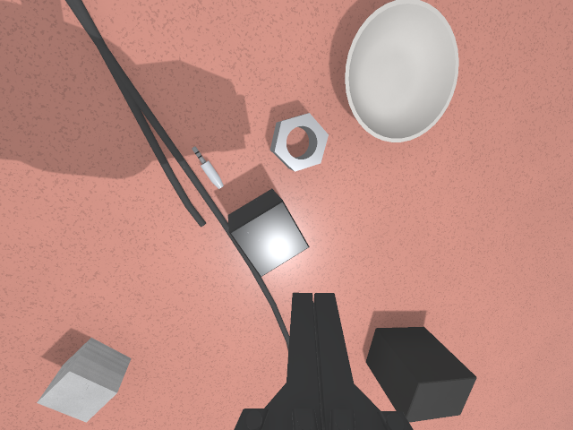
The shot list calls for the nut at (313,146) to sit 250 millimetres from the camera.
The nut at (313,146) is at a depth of 207 millimetres.
